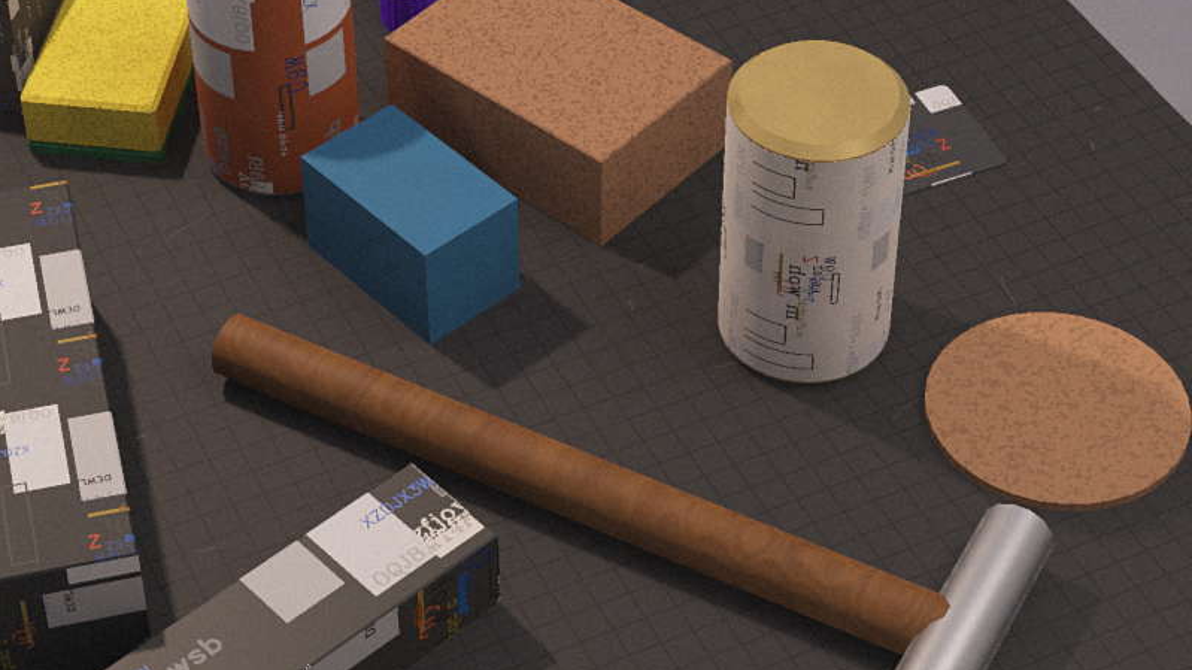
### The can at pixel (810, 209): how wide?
Around 6 cm, I'd say.

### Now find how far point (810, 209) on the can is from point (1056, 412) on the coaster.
I'd say 13 cm.

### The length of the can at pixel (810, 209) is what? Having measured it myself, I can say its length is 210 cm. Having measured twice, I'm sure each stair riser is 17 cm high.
210 cm can't be right. It looks like about 13 cm.

